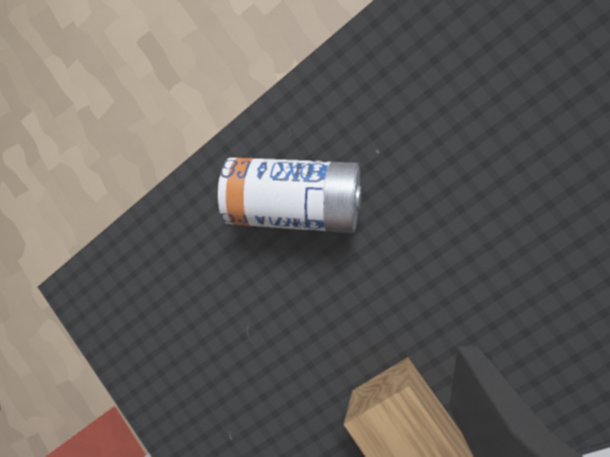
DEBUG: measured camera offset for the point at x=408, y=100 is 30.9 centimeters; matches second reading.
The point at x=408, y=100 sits 30.9 centimeters from the camera.
